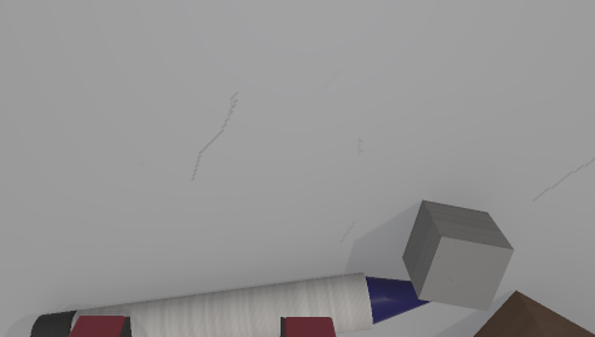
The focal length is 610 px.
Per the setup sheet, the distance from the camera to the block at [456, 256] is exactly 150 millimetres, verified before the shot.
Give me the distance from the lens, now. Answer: 150 millimetres.
